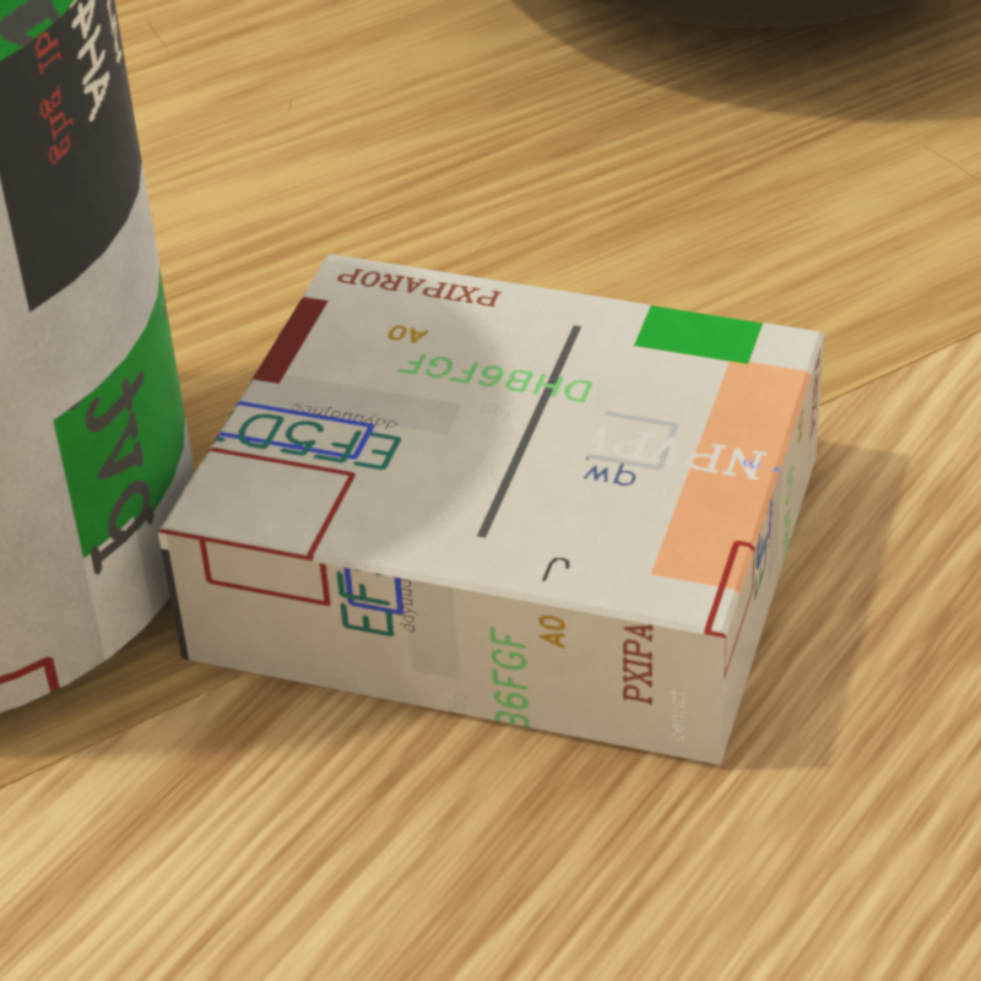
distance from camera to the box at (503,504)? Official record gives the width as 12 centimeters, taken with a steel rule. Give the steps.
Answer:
Actual size = 12.0 cm (given)
Edge pixels: (215, 439), (786, 551)
Apparent size = √((786 − 215)² + (551 − 439)²) = 582 px
Focal length ≈ 2300 px
Distance from the camera = focal length × actual size ÷ apparent size = 2300 × 12.0 ÷ 582 = 47.4 cm
